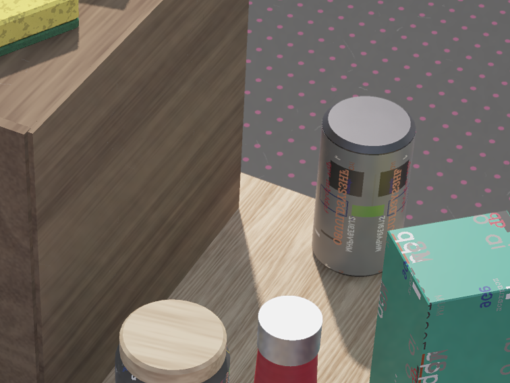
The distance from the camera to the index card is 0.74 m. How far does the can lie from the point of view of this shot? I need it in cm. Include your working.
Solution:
Real span ≈ 13.3 cm
Opposite edges: (353, 276), (371, 97)
Span in pixels = √((371 - 353)² + (276 - 97)²) = 180 px
Focal length ≈ 1750 px
Depth = focal length · real span / span in pixels = 1750 · 13.3 / 180 = 129.3 cm
